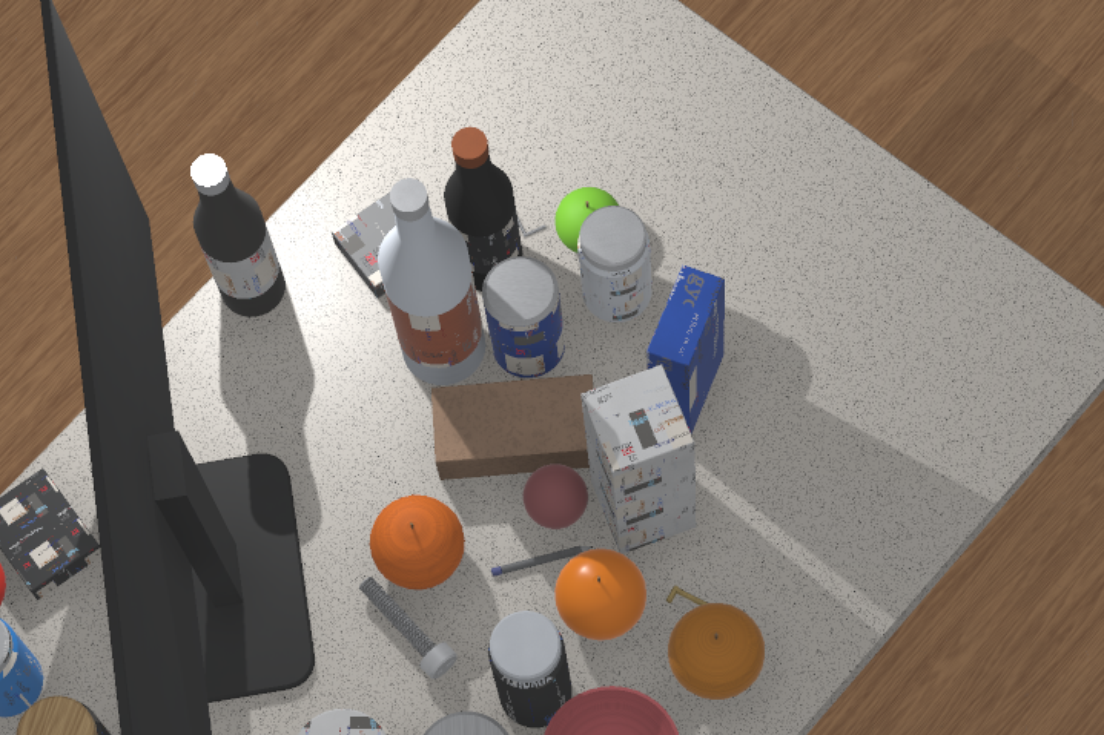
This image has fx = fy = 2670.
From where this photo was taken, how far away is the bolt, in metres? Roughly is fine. 2.3
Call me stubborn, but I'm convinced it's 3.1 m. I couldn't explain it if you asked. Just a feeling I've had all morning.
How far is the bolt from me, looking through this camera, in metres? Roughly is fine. 2.3
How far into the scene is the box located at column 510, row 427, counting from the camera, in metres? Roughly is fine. 2.3
